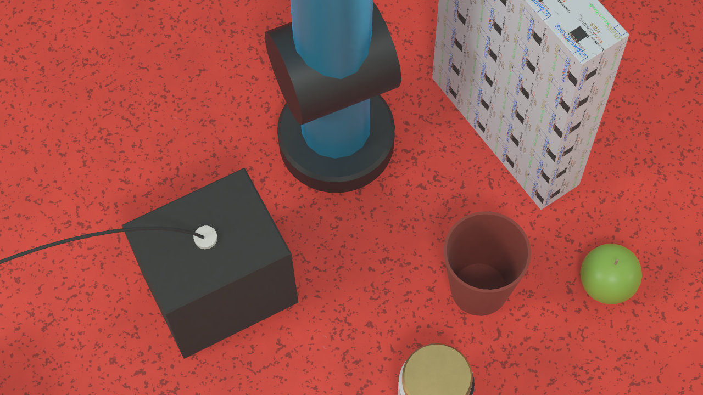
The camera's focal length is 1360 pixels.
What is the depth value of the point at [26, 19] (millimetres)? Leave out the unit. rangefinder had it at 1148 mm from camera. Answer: 1148
